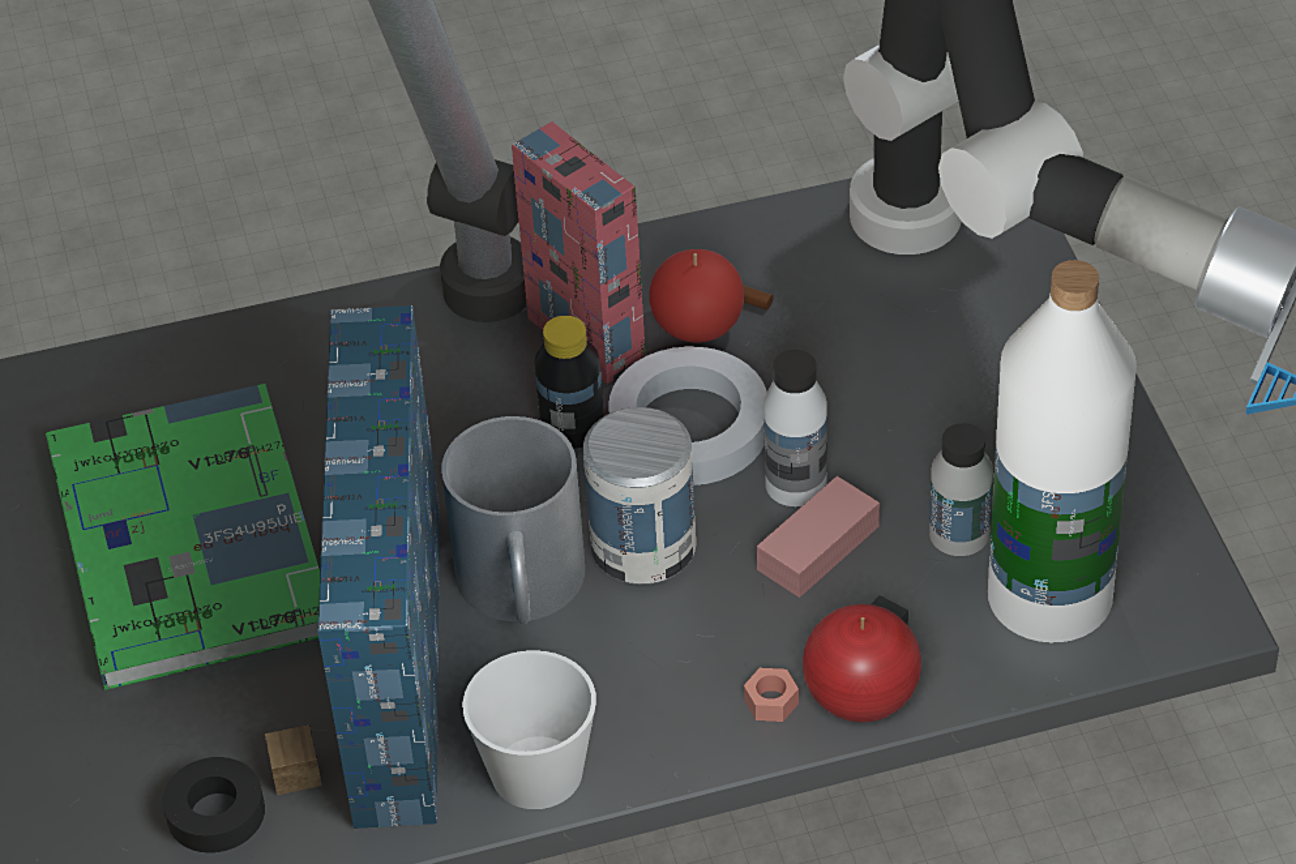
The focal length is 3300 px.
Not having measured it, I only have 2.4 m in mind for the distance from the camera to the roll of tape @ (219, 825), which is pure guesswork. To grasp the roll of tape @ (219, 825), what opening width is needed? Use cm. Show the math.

Distance ≈ 215.1 cm
Endpoints: (164, 814), (262, 795)
Apparent size = √((262 − 164)² + (814 − 795)²) = 100 px
Actual size = distance × apparent size ÷ focal length = 215.1 × 100 ÷ 3300 = 6.5 cm
